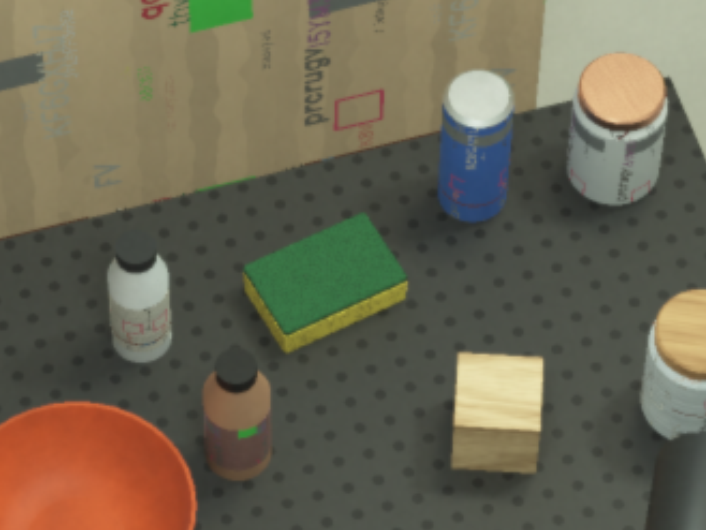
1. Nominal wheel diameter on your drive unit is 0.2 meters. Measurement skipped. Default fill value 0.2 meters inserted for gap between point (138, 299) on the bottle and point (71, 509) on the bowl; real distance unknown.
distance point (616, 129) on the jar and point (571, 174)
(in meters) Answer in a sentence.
In the real scene, point (616, 129) on the jar and point (571, 174) are separated by 0.09 meters, point to point.
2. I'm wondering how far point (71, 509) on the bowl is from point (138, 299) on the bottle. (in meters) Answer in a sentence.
A straight line from point (138, 299) on the bottle to point (71, 509) on the bowl would be 0.16 meters long.
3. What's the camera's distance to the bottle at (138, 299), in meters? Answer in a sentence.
Along the camera's viewing axis, the bottle at (138, 299) is 2.76 meters out.
